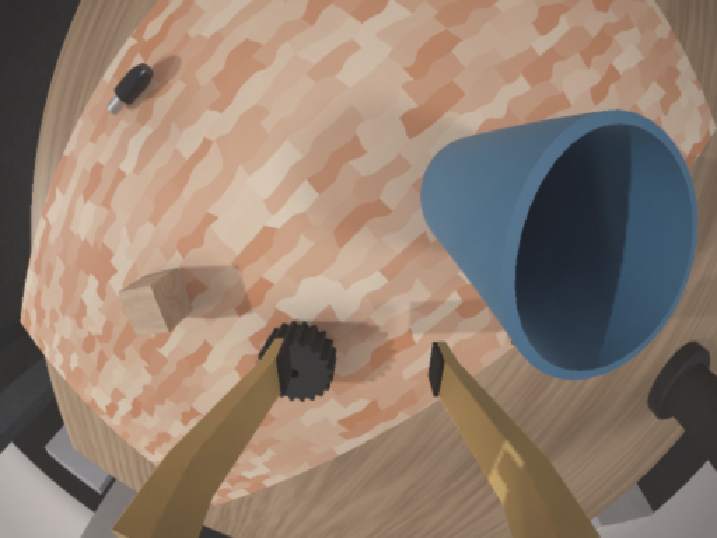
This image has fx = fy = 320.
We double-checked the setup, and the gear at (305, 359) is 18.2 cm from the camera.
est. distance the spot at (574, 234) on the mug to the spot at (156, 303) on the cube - 23.1 cm
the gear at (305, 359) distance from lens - 18.2 cm
